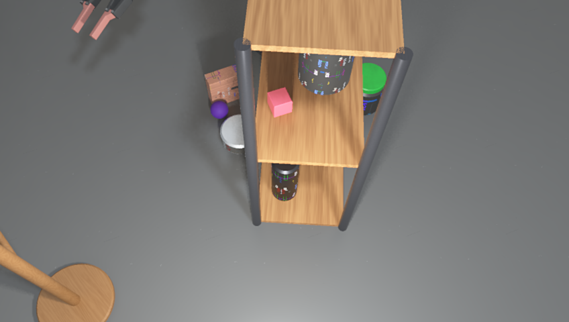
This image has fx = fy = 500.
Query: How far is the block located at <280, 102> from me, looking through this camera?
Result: ~783 millimeters
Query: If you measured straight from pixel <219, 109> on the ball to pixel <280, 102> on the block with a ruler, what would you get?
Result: ~339 millimeters
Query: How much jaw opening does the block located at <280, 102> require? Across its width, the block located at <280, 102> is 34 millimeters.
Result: 34 millimeters
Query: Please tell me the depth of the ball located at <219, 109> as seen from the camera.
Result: ~1055 millimeters
